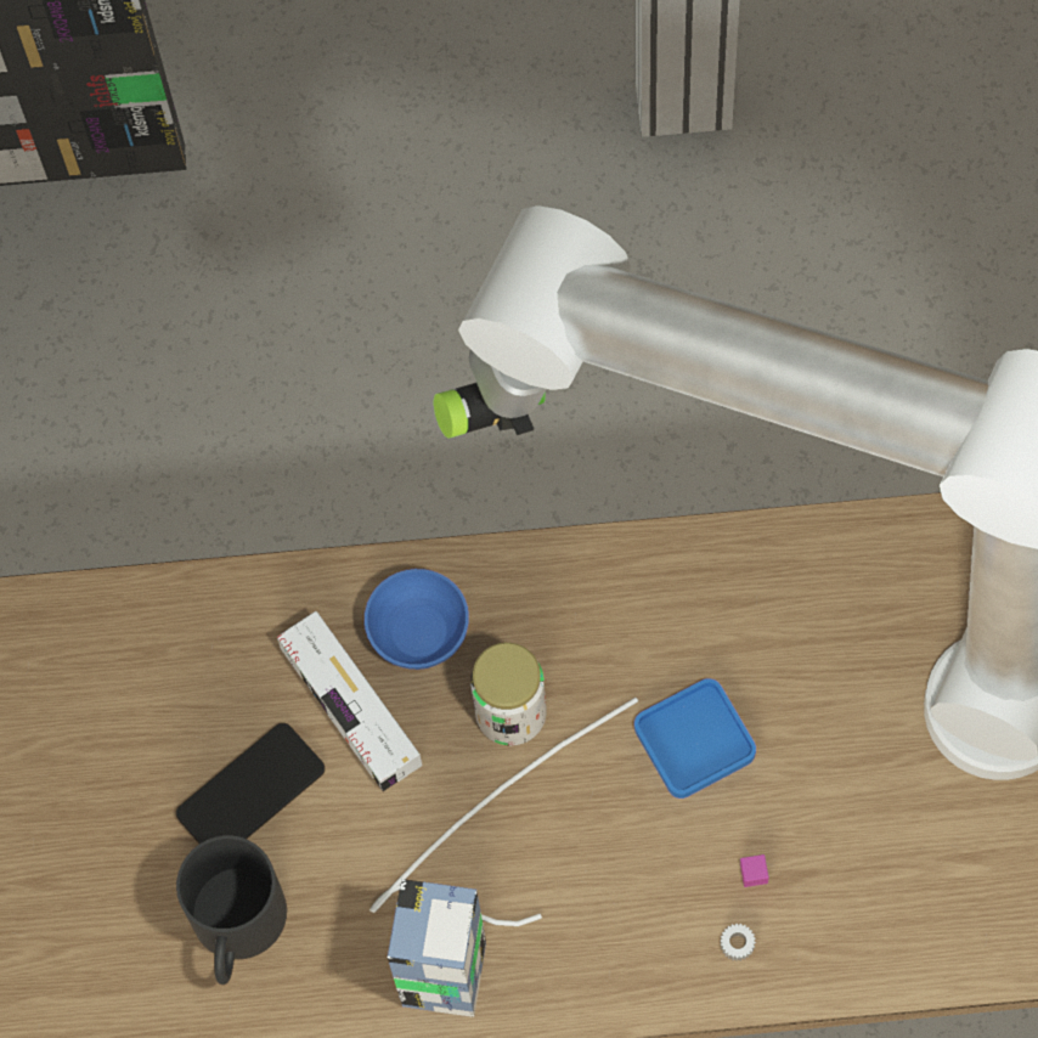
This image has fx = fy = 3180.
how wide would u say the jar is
0.07 m
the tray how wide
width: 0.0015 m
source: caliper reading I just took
About 0.09 m, going by the photo. Is 0.0015 m a typo?
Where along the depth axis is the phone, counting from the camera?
3.07 m
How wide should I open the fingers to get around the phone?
0.07 m
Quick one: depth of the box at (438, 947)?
2.81 m
